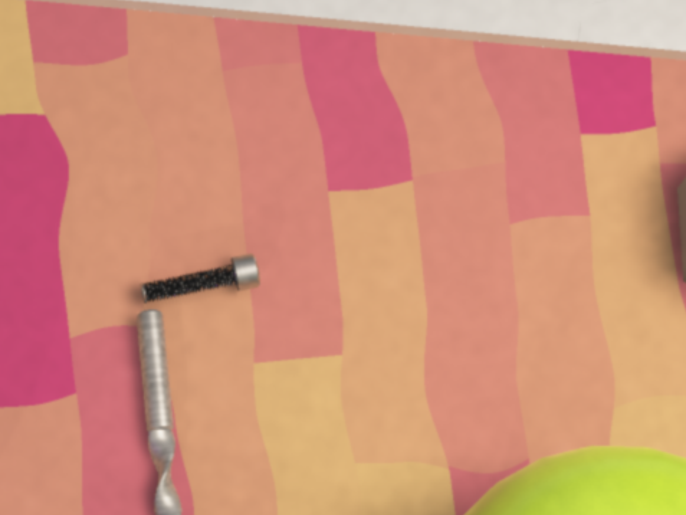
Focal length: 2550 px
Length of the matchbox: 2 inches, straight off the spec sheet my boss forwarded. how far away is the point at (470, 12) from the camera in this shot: roughly 23 inches
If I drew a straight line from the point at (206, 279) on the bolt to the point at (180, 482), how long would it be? roughly 2 inches
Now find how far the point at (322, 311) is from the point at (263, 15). roughly 3 inches
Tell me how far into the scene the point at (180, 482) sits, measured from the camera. roughly 22 inches
